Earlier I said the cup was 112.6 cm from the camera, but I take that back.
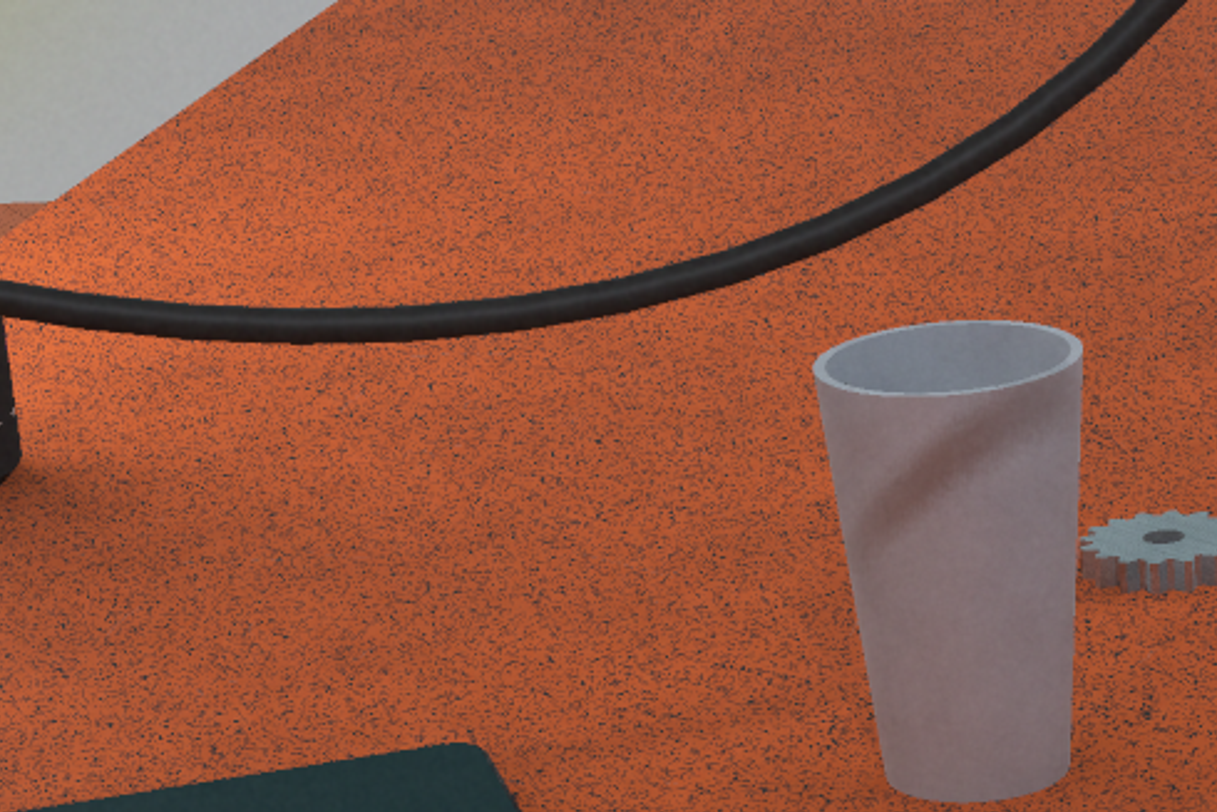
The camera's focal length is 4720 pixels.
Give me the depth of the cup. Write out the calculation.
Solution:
True size: about 5.6 cm
Edge pixels: (848, 561), (1074, 561)
Size in the image = 1074 - 848 = 226 px
Depth = focal length * true size / size in the image = 4720 * 5.6 / 226 = 117.0 cm
